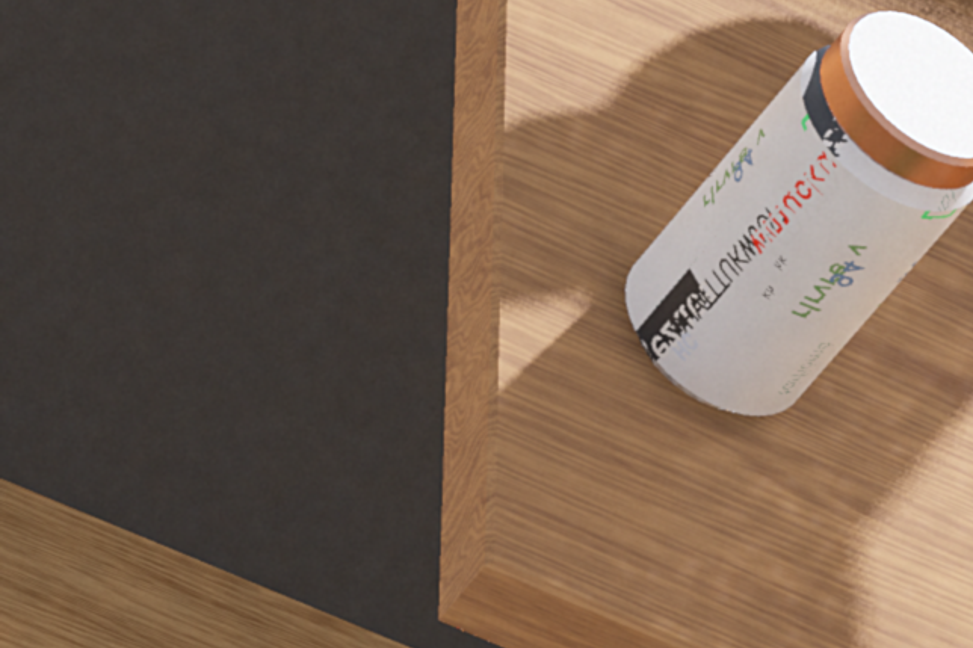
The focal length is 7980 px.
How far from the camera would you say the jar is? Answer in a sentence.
The jar sits about 7.7 ft away.

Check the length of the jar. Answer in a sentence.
I'd say 0.4 ft.

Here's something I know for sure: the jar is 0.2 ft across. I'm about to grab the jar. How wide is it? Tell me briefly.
Using the given value, 0.2 ft.

